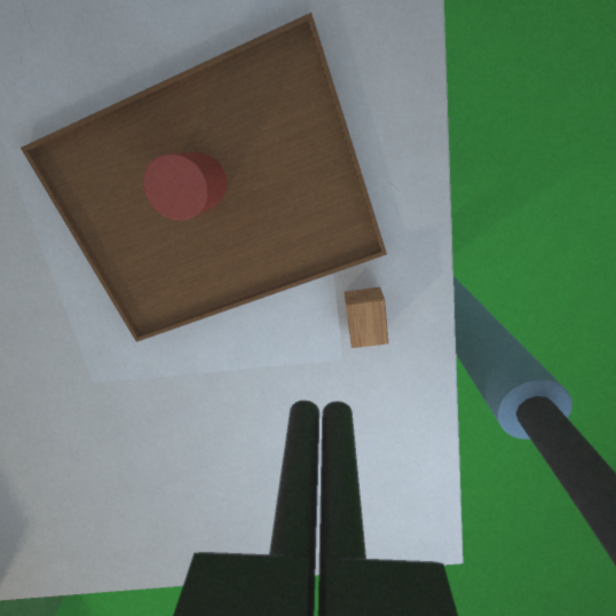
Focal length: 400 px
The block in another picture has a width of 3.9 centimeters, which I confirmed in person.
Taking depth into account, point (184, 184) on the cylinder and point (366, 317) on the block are 22.5 centimeters apart.
